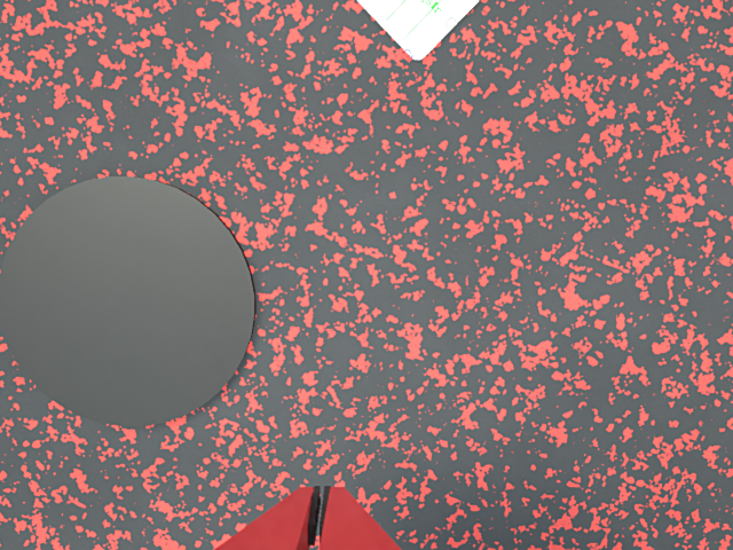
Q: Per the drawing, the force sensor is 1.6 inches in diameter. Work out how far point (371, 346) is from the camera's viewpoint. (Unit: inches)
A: 9.7 inches
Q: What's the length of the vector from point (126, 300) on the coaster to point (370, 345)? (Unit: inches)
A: 3.8 inches
